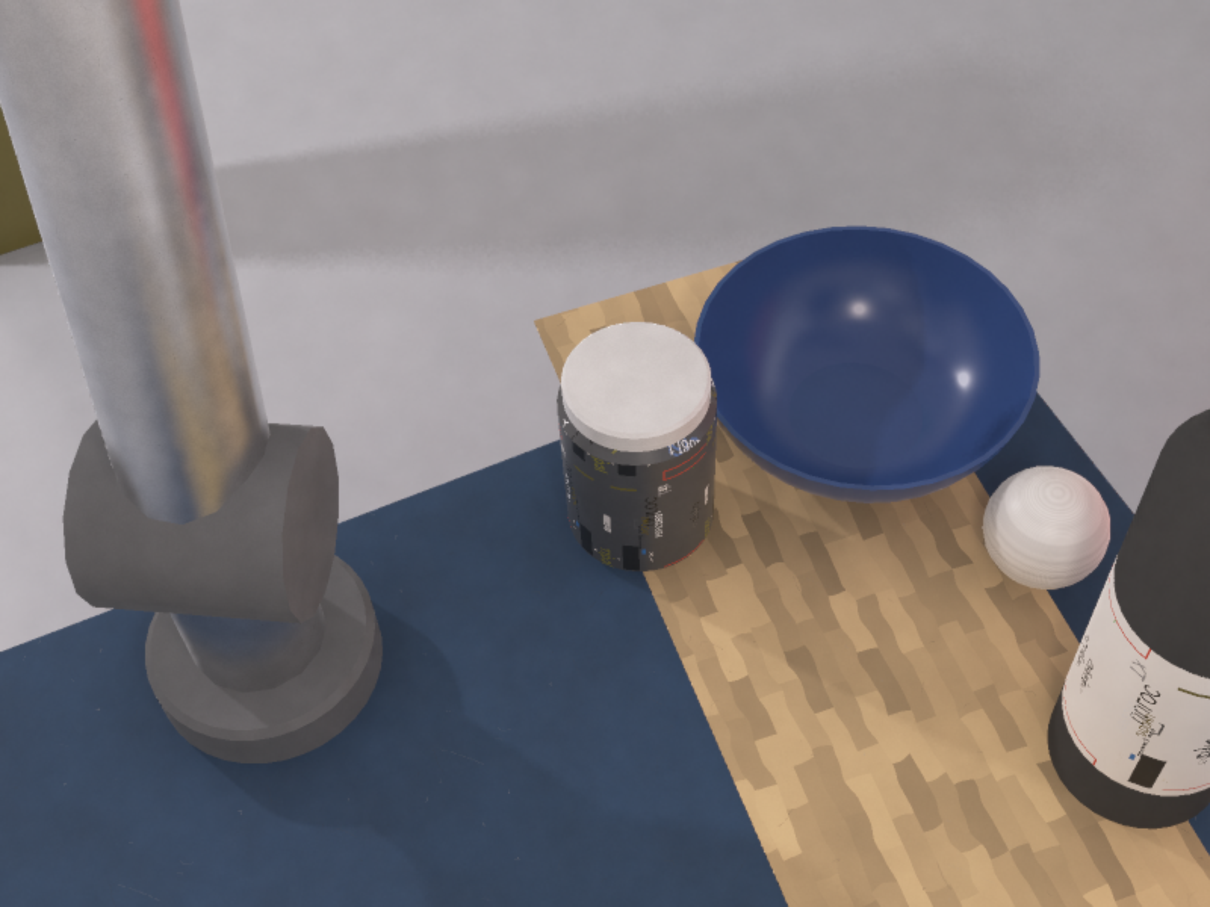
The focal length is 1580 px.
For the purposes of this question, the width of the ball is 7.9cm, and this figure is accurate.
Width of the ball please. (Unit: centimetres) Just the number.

7.9

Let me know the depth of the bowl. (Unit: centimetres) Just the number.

118.5

